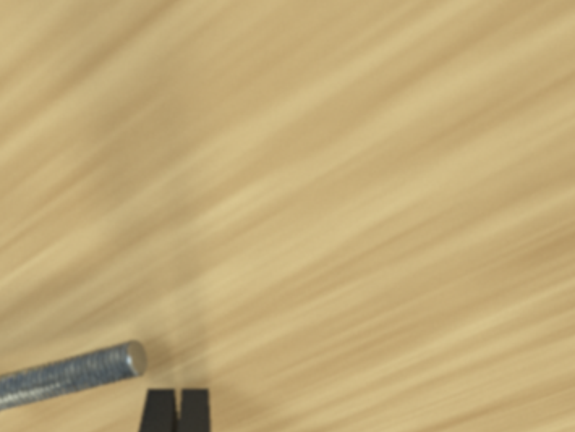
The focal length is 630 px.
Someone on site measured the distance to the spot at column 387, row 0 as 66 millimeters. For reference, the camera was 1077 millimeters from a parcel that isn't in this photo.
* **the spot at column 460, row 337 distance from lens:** 104 millimeters.
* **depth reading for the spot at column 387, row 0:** 66 millimeters.
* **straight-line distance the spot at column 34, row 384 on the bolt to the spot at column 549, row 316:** 82 millimeters.
